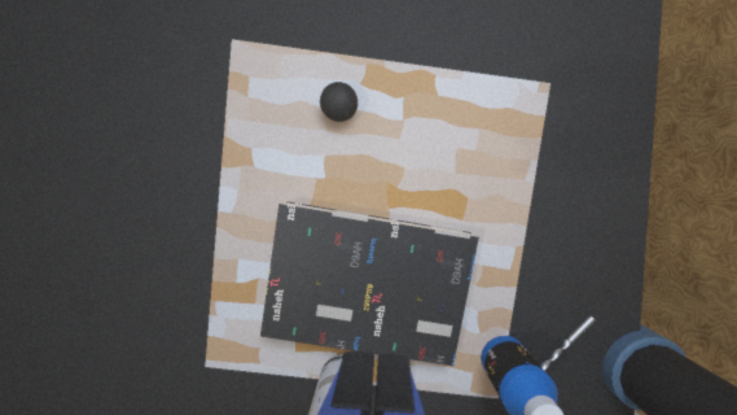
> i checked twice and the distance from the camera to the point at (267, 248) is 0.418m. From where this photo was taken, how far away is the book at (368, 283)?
About 0.384m
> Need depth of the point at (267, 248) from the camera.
0.418m
